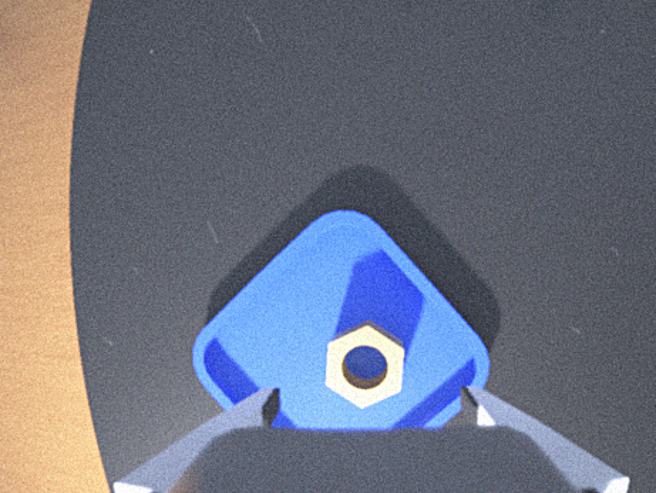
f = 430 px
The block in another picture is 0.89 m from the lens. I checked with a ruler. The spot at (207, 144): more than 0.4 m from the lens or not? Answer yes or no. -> No.
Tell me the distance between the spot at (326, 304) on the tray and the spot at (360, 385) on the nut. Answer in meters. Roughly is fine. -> 0.05 m.
